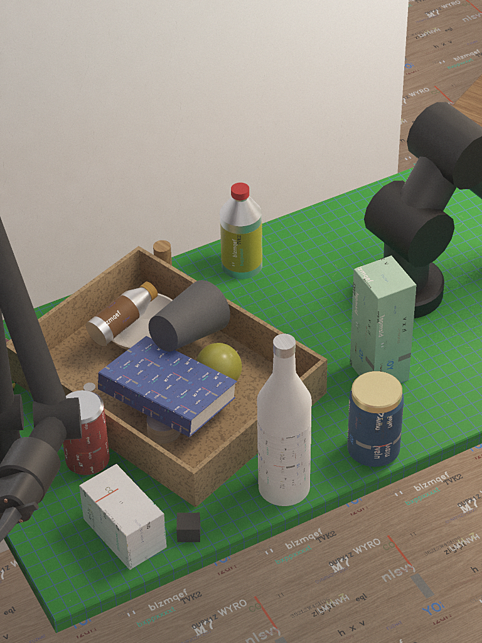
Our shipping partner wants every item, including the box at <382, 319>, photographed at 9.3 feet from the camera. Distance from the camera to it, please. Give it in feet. 7.9 feet or so.
